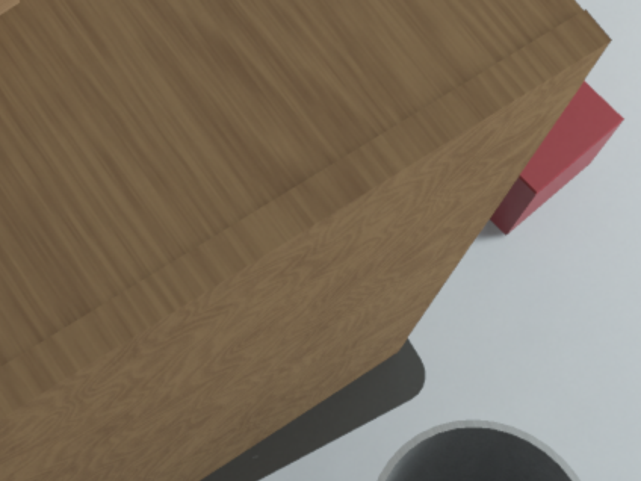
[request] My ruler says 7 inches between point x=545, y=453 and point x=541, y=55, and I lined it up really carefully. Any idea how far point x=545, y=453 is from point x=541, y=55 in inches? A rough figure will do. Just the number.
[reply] 7
